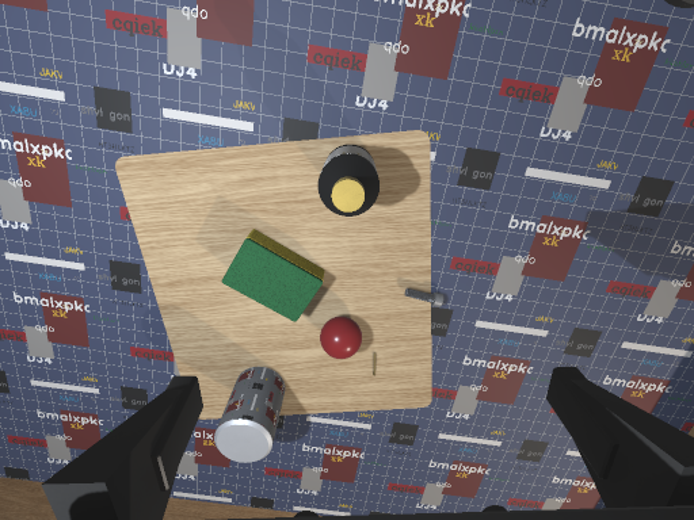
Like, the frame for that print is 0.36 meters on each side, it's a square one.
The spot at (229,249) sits 0.515 meters from the camera.
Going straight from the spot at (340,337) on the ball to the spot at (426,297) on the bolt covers 0.124 meters.
